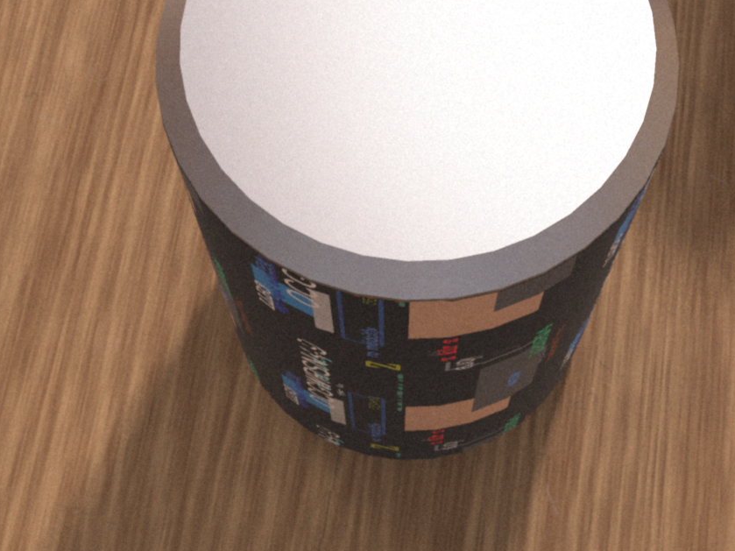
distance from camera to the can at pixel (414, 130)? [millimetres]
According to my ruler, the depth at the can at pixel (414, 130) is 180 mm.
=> 180 mm
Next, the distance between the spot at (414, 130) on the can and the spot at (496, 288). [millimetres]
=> 23 mm
